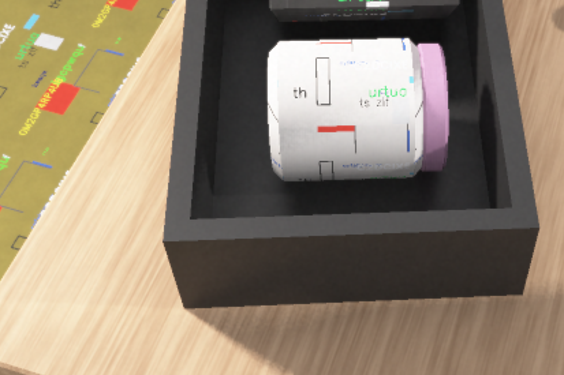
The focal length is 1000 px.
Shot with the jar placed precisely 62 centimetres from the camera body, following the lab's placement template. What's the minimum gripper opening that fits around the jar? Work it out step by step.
Depth = 62.0 cm, as given
Edge pixels: (268, 111), (447, 107)
Size in pixels = √((447 − 268)² + (111 − 107)²) = 179 px
Real size = depth × size in pixels / focal length = 62.0 × 179 / 1000 = 11.1 cm
